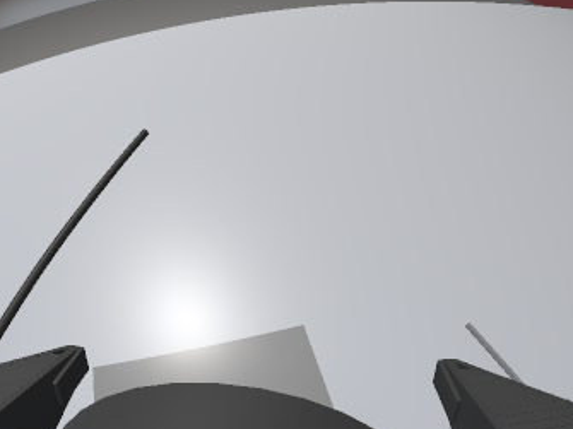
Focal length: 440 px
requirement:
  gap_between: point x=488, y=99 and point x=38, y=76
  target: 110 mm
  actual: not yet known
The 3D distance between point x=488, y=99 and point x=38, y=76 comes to 431 mm.
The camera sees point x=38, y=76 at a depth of 383 mm.
